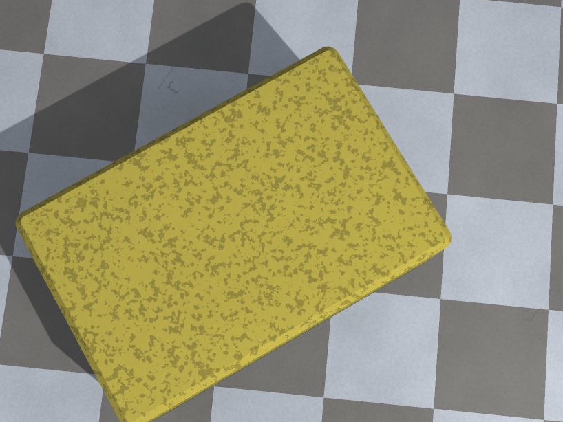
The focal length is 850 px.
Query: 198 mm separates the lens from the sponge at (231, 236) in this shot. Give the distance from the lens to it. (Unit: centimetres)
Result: 19.8
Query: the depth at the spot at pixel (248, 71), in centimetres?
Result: 24
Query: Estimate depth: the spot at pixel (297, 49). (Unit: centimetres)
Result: 24.1
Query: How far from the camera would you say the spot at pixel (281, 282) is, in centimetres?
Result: 19.6
